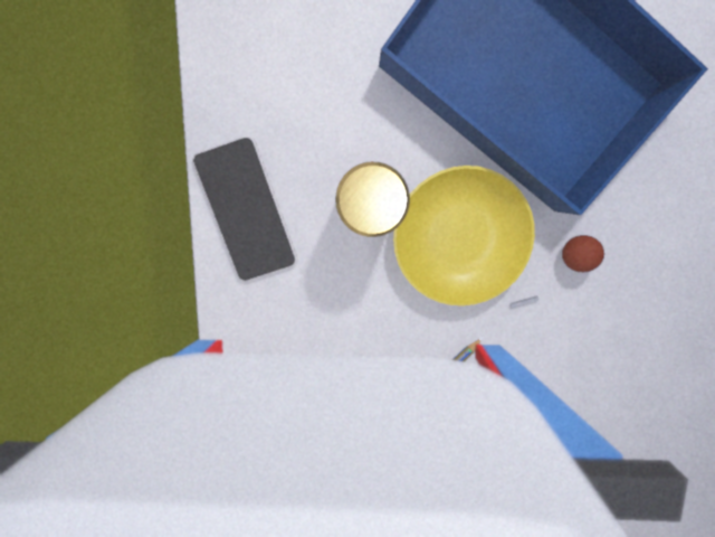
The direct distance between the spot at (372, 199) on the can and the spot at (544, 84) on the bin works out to 10 in.
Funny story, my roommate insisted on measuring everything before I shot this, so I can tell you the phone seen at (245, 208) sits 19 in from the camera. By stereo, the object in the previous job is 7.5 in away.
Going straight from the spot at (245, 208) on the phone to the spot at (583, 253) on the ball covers 15.1 in.
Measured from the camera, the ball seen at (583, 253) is 17.9 in away.
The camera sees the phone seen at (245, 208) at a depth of 19 in.
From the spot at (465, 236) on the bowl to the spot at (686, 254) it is 10.5 in.
